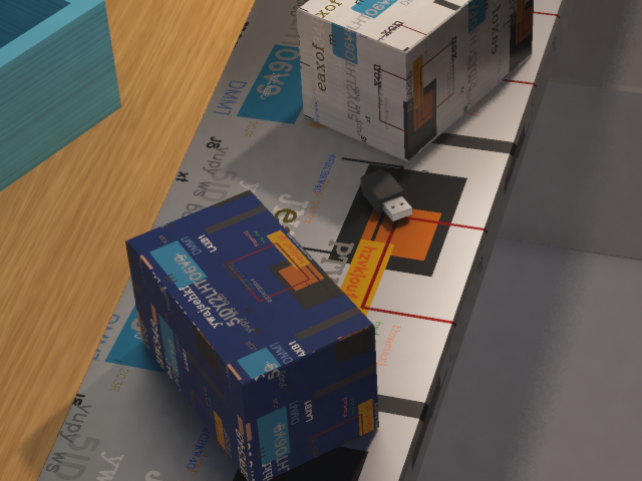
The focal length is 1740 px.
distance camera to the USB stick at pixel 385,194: 93.4 centimetres.
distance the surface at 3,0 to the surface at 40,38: 8.4 centimetres.
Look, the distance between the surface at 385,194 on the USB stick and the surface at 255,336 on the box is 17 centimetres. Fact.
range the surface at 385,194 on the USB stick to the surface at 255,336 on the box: 17 centimetres.
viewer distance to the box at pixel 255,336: 71.2 centimetres.
